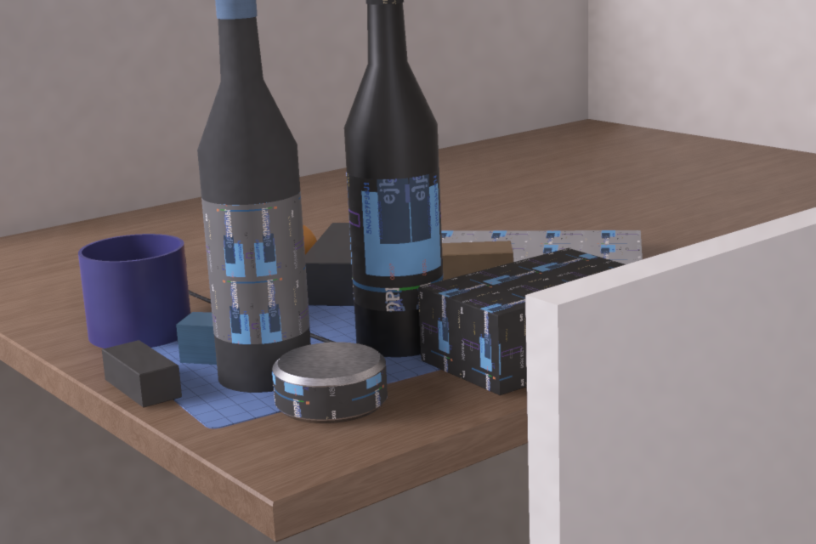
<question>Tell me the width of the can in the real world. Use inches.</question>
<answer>My estimate is 3.2 inches.</answer>
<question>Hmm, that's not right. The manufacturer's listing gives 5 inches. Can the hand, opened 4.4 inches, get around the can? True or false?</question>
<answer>False</answer>
